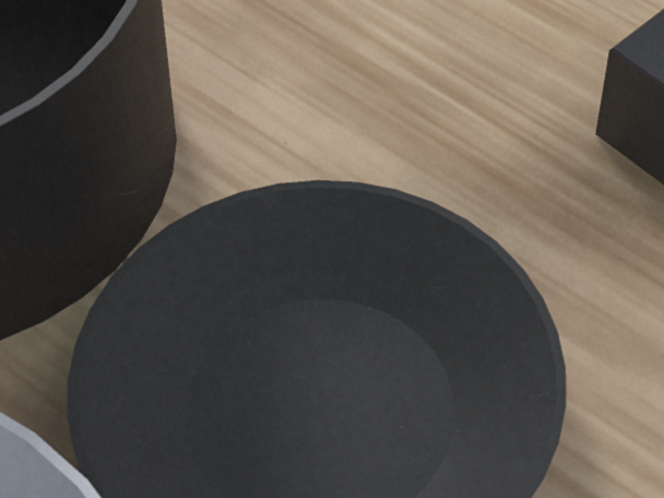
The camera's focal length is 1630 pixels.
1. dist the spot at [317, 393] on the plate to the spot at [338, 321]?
They're about 0.027 meters apart.
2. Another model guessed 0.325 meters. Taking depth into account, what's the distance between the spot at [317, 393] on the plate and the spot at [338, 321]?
0.027 meters
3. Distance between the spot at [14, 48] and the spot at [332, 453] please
It comes to 0.199 meters.
